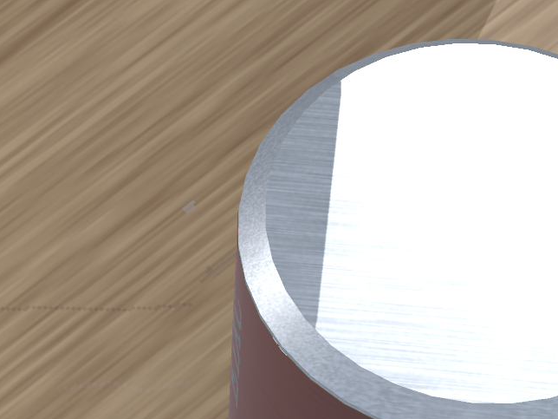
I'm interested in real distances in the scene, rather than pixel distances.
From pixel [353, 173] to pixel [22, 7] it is 0.171 m.
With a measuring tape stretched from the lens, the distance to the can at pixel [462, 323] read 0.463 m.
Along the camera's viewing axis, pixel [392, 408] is 0.457 m out.
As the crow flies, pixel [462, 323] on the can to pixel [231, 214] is 0.148 m.
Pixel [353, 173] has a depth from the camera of 0.478 m.
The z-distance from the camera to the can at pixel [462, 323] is 0.463 m.
